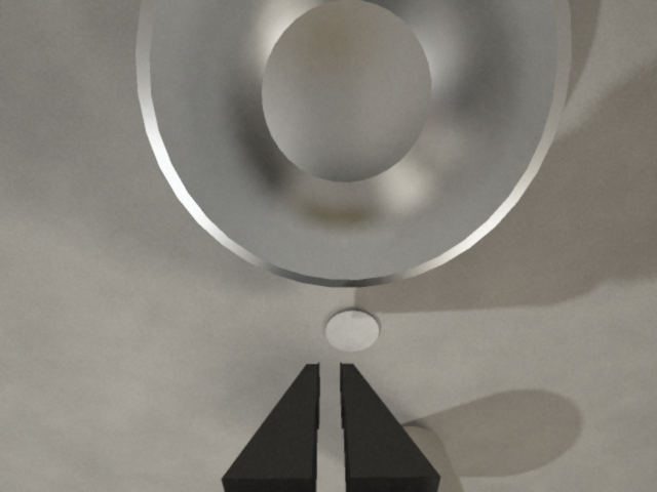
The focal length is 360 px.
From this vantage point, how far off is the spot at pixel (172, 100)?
Roughly 0.091 metres
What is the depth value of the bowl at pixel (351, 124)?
Roughly 0.115 metres
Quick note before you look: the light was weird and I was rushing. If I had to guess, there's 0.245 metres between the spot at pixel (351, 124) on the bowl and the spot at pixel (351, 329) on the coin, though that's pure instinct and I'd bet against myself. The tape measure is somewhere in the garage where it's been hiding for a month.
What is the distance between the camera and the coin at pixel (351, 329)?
Roughly 0.159 metres
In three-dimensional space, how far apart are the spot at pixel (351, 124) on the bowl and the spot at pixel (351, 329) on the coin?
Roughly 0.087 metres
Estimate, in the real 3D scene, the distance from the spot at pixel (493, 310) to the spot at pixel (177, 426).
Roughly 0.172 metres
